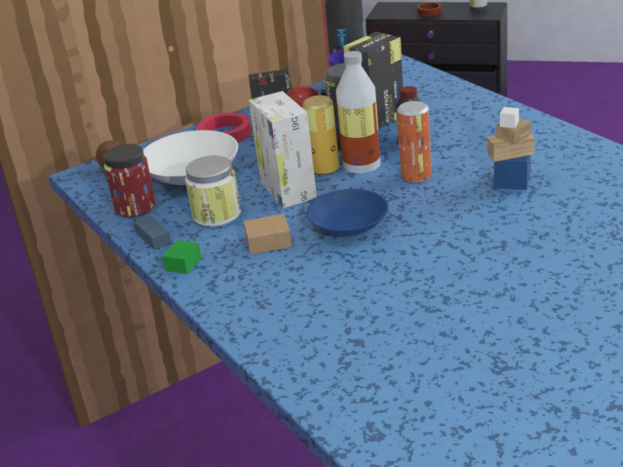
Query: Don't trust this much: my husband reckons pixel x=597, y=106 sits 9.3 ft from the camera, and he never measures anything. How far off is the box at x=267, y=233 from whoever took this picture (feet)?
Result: 5 ft.
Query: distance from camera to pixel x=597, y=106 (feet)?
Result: 12.7 ft.
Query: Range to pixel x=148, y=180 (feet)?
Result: 5.4 ft.
